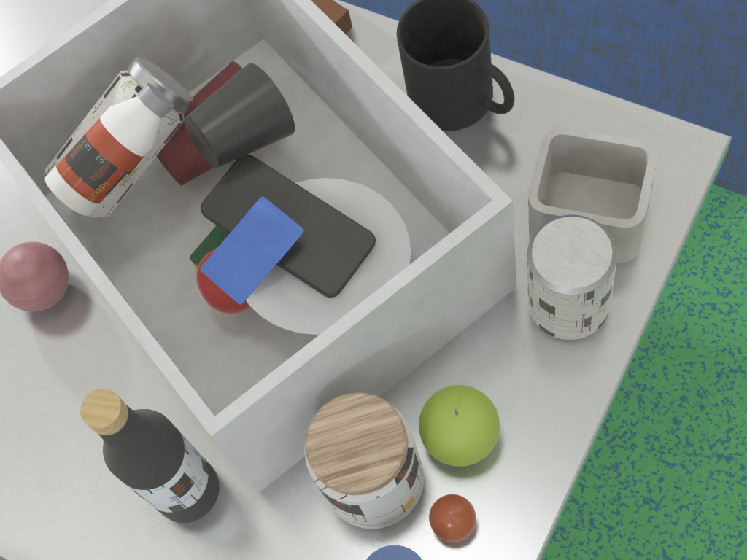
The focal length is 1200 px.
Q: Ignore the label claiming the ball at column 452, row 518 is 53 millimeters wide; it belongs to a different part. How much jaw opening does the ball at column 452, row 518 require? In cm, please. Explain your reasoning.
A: Depth: about 99.6 cm
Edges: (429, 518), (475, 518)
Size in the image = 475 - 429 = 46 px
Physical size = depth * size in the image / focal length = 99.6 * 46 / 1200 = 3.8 cm
